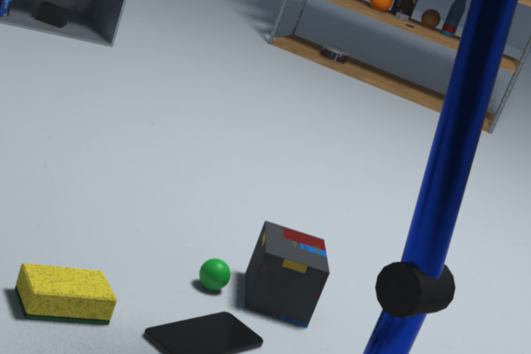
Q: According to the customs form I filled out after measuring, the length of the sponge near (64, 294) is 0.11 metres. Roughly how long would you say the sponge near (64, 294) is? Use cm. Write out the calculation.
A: Real size = 11.0 cm (from the question)
Answer: 11.0 cm
